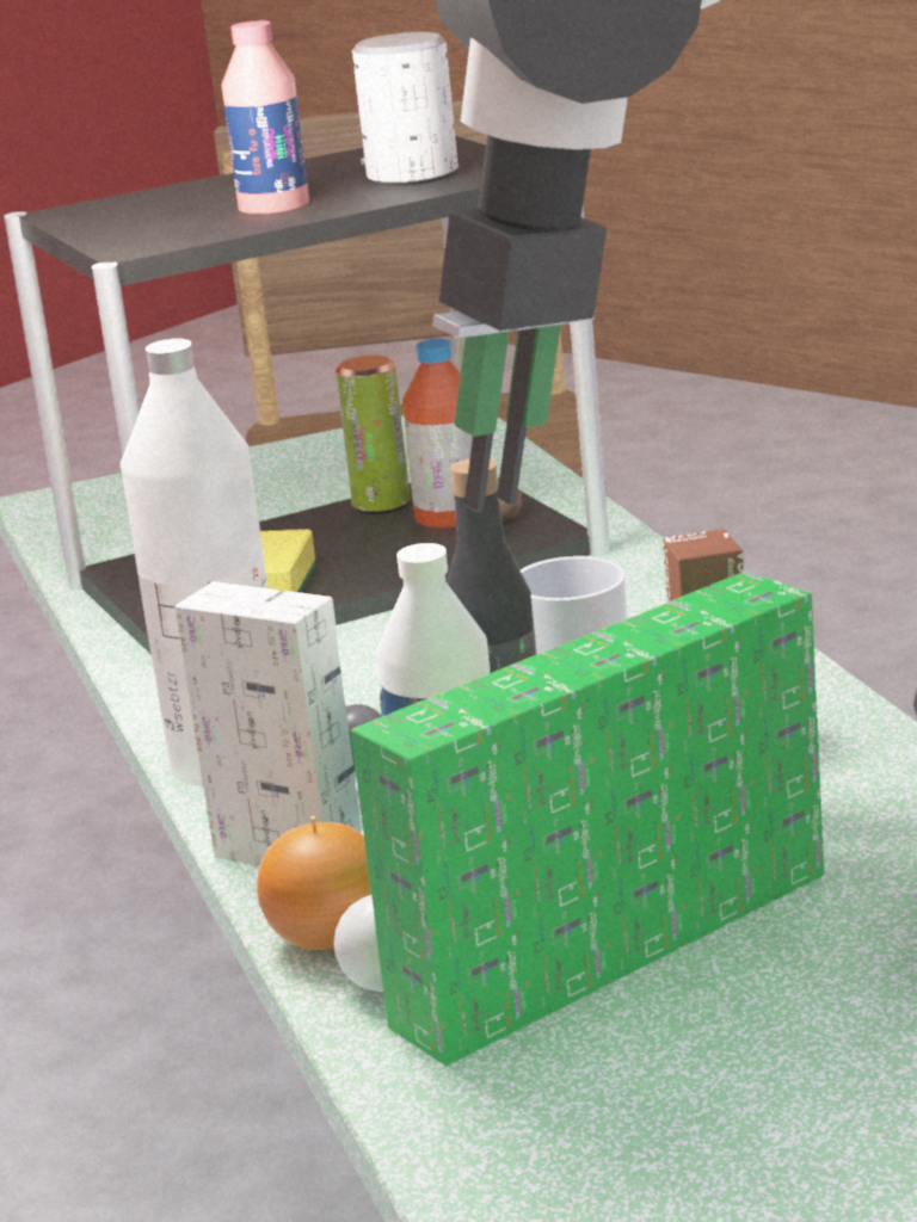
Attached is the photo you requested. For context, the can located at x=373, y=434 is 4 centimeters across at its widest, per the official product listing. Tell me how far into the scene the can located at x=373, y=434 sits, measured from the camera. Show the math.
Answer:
True span = 4.0 cm (from the question)
Edges: (344, 438), (402, 431)
Span in pixels = √((402 - 344)² + (438 - 431)²) = 58 px
Focal length ≈ 2390 px
Distance = focal length · true span / span in pixels = 2390 · 4.0 / 58 = 164.8 cm
